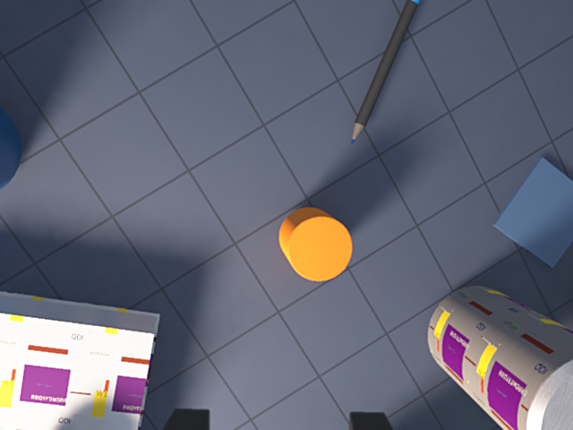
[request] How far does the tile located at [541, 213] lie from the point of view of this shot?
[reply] The depth is 35.2 centimetres.
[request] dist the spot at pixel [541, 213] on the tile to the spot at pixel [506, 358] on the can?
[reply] Straight line: 12.8 centimetres.
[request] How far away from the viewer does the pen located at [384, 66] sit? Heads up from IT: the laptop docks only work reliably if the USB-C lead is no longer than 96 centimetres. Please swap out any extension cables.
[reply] It's about 31.8 centimetres away.
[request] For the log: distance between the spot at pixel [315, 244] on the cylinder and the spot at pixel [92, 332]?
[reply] They're about 13.6 centimetres apart.
